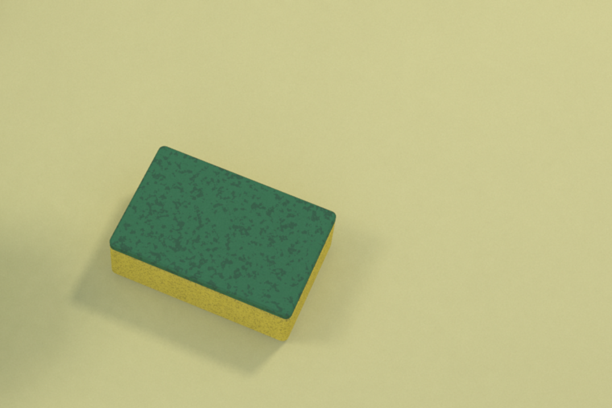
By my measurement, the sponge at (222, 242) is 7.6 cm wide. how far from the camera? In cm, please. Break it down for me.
Real size = 7.6 cm (from the question)
Edge pixels: (194, 305), (246, 177)
Apparent size = sqrt((246 - 194)^2 + (305 - 177)^2) = 138 px
Focal length ≈ 1550 px
Depth = focal length * real size / apparent size = 1550 * 7.6 / 138 = 85.4 cm
